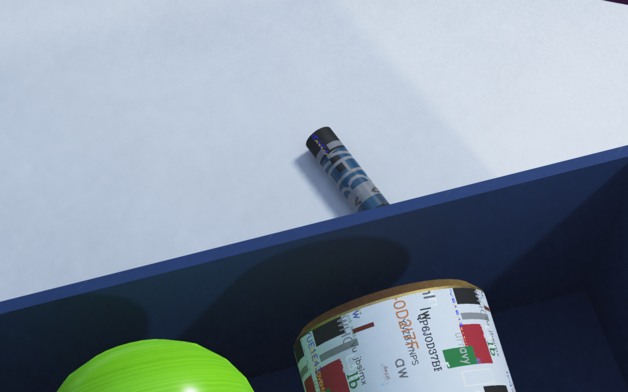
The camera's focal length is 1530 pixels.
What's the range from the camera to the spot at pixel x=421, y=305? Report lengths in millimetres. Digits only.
533
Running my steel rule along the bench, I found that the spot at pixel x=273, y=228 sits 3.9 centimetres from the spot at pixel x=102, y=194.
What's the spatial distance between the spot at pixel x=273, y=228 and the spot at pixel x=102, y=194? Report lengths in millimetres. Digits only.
39
